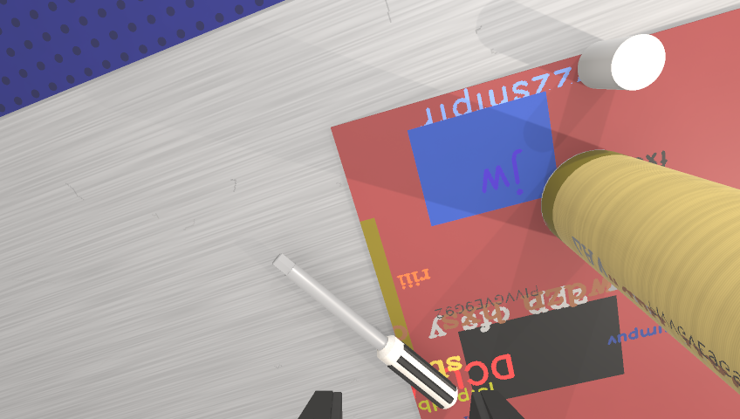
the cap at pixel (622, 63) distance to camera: 166 mm
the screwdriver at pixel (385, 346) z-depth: 232 mm
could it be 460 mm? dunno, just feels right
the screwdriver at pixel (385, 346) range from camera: 232 mm
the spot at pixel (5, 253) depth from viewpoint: 232 mm
